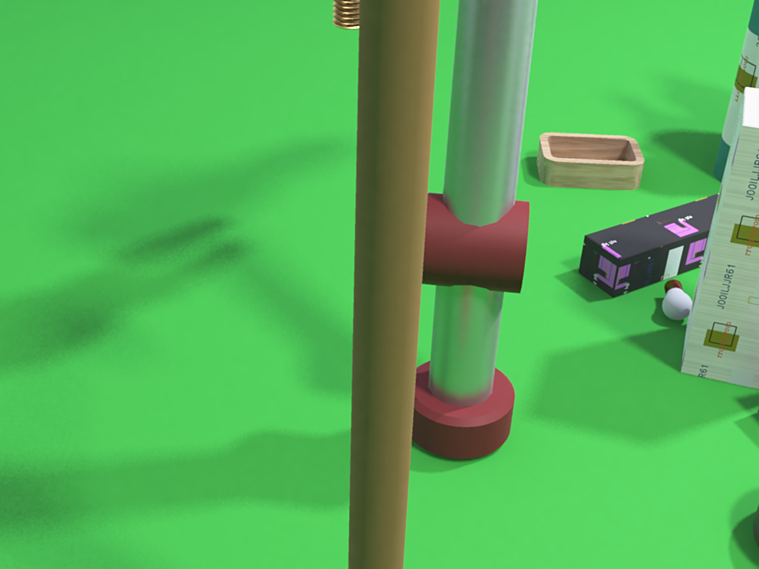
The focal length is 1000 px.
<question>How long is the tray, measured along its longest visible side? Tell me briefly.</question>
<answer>It's about 10 centimetres long.</answer>
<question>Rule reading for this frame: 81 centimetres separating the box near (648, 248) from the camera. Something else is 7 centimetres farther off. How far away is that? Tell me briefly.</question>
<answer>Going by the figure you gave, it's 88 centimetres.</answer>
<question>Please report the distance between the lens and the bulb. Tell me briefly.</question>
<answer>78 centimetres.</answer>
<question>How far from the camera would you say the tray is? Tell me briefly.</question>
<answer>The camera is 96 centimetres from the tray.</answer>
